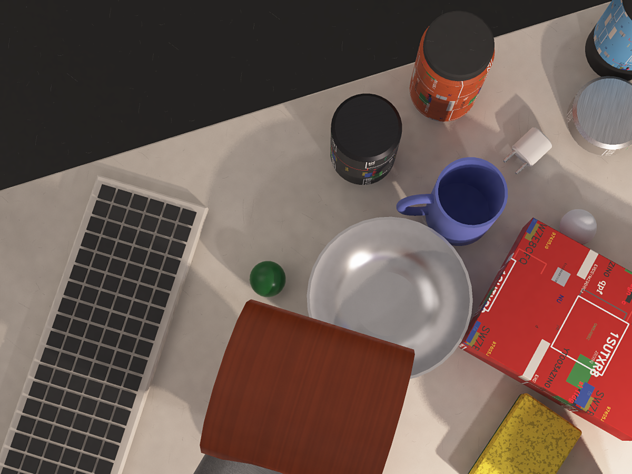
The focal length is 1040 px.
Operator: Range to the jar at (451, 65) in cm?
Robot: Depth: 104.5 centimeters.
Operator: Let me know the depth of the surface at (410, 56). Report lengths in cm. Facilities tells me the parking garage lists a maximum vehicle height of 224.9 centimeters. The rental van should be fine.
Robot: Looks like 186.7 centimeters.
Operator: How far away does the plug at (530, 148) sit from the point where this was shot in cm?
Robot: 116 centimeters or so.
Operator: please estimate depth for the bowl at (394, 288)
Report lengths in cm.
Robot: I'd estimate 115 centimeters.
